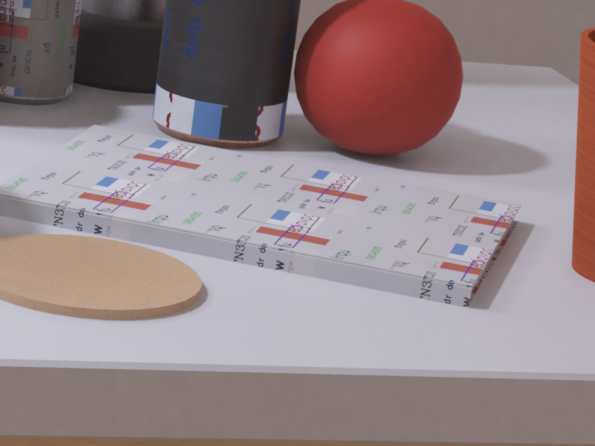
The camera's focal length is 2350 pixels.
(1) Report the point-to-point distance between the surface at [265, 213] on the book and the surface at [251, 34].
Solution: About 14.6 cm
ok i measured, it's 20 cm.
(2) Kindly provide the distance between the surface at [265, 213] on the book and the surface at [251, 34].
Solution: 20 cm
